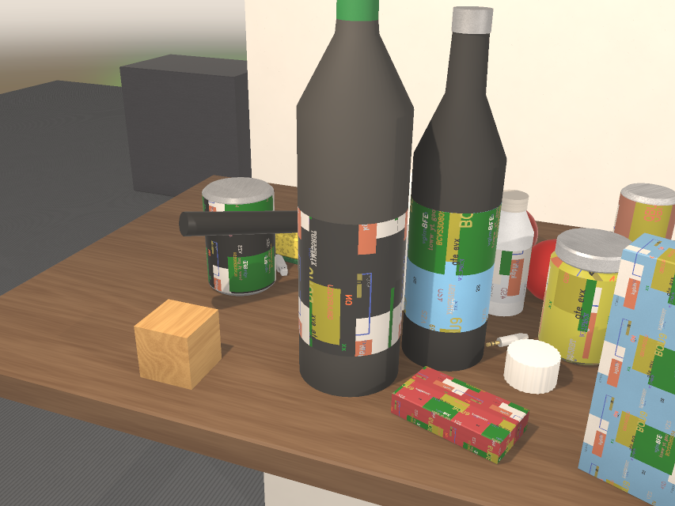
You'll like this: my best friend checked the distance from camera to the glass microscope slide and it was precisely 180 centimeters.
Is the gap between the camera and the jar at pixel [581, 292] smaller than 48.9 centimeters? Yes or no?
no
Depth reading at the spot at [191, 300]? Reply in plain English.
The spot at [191, 300] sits about 71.8 centimeters away.
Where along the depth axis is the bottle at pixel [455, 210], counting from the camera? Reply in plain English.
Estimated at 54.4 centimeters.
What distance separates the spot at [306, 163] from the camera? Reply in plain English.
The depth is 50.5 centimeters.
